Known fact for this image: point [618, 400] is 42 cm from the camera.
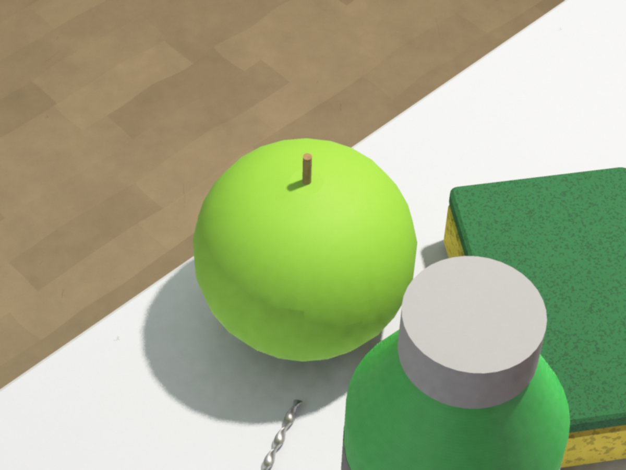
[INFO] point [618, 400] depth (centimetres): 42
